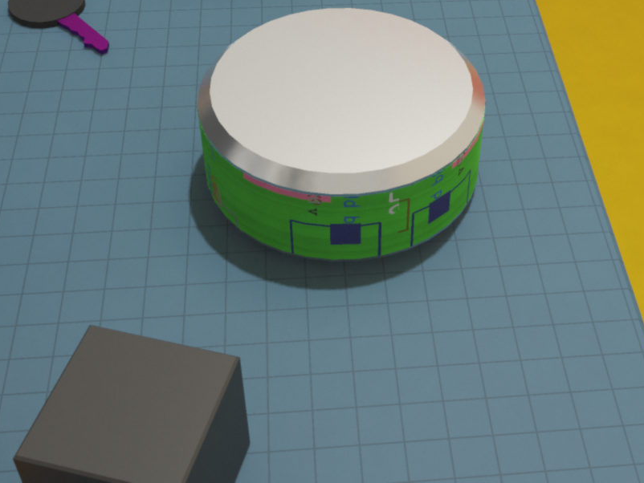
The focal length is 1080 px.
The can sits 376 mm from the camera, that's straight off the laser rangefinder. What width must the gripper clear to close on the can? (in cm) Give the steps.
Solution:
Depth ≈ 37.6 cm (from the question)
Edge pixels: (201, 134), (481, 134)
Span in the image = 481 - 201 = 280 px
Physical span = depth * span in the image / focal length = 37.6 * 280 / 1080 = 9.7 cm
